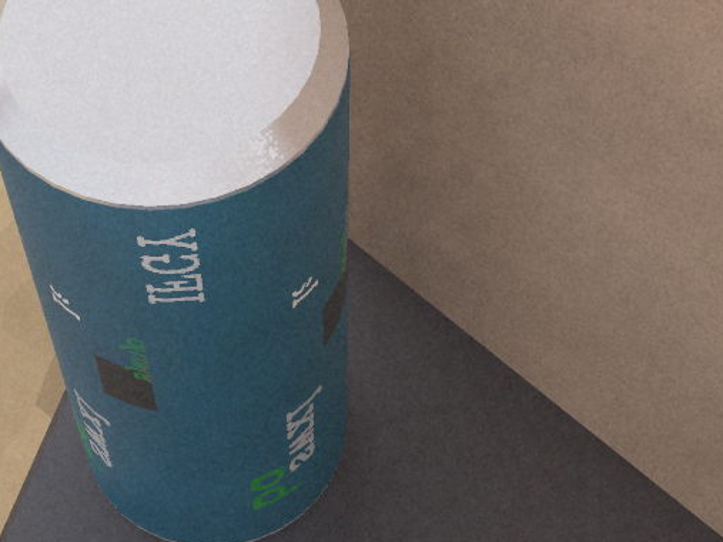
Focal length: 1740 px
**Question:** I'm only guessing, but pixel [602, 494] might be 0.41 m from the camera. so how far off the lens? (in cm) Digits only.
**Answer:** 35.2

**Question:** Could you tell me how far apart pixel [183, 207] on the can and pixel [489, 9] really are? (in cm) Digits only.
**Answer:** 7.3

